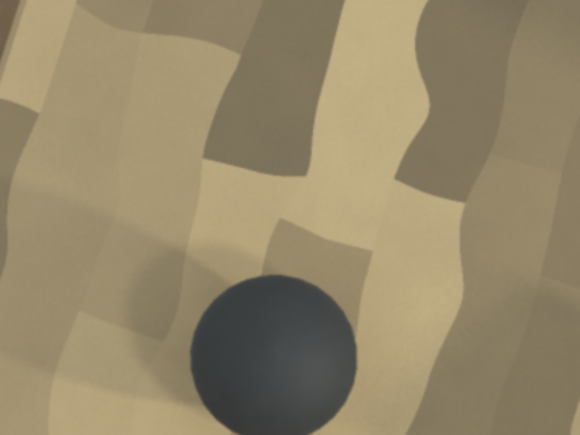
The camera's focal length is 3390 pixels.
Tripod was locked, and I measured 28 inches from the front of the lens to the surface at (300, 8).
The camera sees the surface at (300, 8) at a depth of 28 inches.
